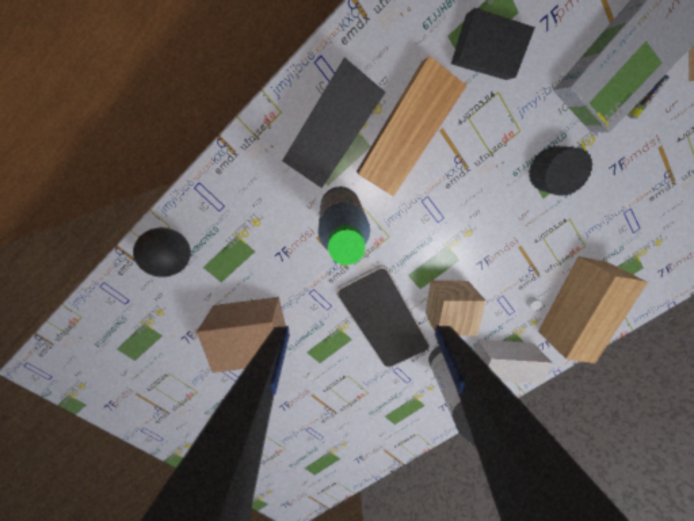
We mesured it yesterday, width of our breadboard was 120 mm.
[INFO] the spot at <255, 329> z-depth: 361 mm
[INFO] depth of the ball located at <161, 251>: 324 mm
